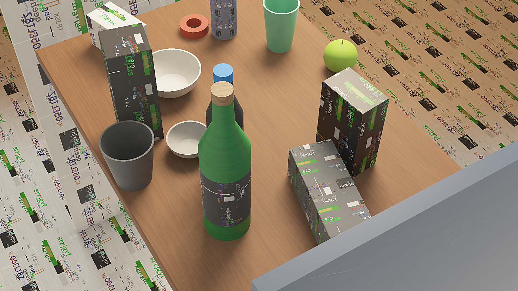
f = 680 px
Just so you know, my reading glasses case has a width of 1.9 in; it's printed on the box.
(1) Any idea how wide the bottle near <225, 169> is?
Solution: ~2.9 in.
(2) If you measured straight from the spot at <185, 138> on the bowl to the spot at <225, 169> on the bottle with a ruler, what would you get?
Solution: ~11.4 in.
